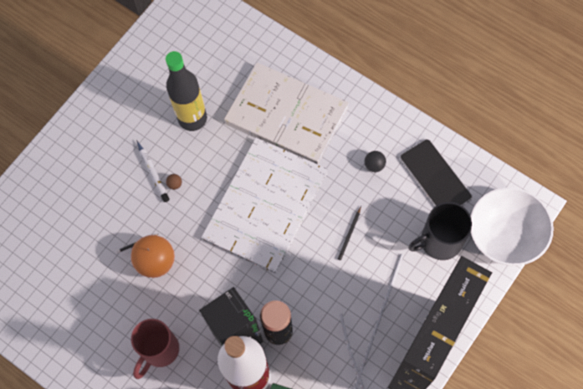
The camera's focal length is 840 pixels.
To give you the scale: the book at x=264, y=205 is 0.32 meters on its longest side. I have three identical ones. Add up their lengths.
0.96 meters.
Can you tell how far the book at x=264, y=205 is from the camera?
Around 2.24 meters.
